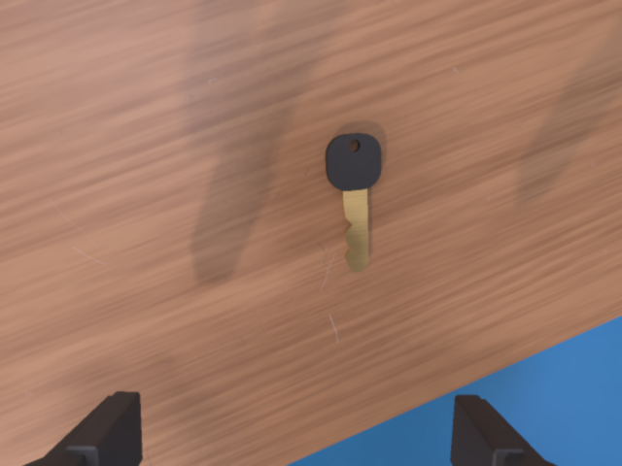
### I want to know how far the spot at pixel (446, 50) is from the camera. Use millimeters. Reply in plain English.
Seen from the camera, the spot at pixel (446, 50) lies at a depth of 125 millimetres.

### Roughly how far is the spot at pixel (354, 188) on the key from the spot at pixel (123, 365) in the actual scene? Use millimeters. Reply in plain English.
The Euclidean distance from the spot at pixel (354, 188) on the key to the spot at pixel (123, 365) measures 98 millimetres.

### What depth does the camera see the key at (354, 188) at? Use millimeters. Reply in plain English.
The distance between the lens and the key at (354, 188) is 129 millimetres.

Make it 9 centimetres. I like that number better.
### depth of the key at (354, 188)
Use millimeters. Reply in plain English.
In camera coordinates, the key at (354, 188) has a depth of 129 millimetres.

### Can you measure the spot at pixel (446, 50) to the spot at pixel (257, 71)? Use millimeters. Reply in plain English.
The Euclidean distance from the spot at pixel (446, 50) to the spot at pixel (257, 71) measures 61 millimetres.

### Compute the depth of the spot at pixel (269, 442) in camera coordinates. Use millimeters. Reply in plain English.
Seen from the camera, the spot at pixel (269, 442) lies at a depth of 155 millimetres.

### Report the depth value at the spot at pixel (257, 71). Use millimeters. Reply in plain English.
In camera coordinates, the spot at pixel (257, 71) has a depth of 115 millimetres.

